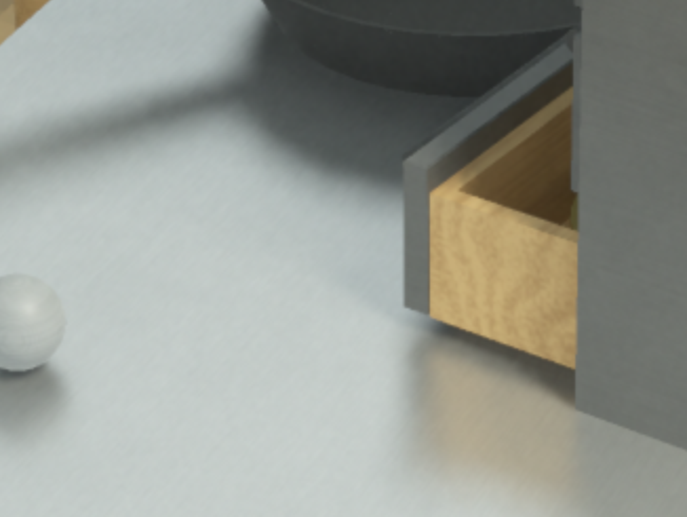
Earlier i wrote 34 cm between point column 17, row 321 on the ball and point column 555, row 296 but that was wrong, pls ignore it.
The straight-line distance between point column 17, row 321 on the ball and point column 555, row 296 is 22 cm.
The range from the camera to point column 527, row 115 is 178 cm.
